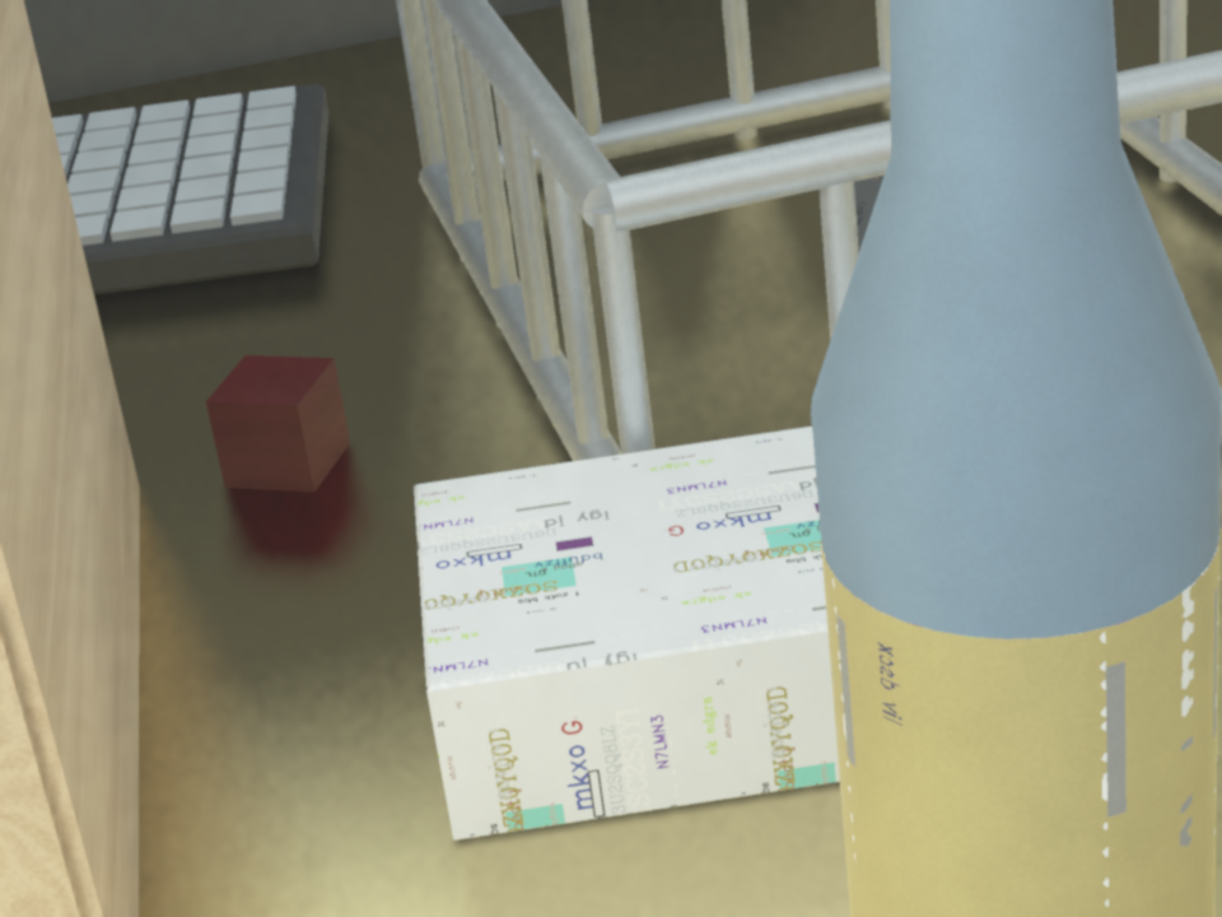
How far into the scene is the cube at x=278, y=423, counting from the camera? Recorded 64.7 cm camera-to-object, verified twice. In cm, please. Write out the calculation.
Distance: about 64.7 cm (as stated)
Answer: 64.7 cm
